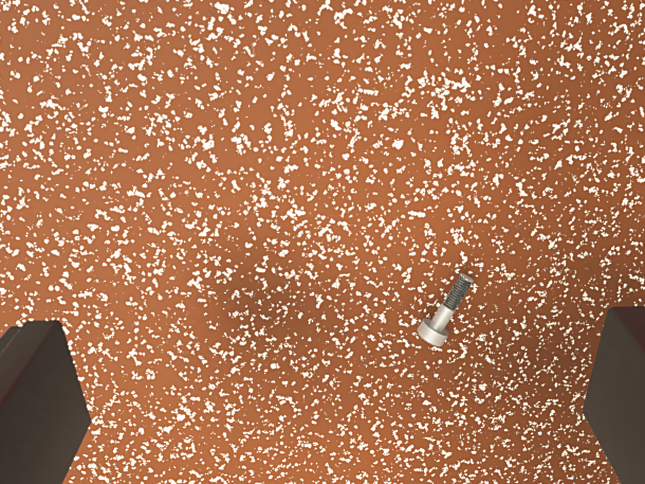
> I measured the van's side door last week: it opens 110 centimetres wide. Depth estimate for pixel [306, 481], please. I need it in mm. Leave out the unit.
209
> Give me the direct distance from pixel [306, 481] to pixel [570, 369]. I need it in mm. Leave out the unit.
104
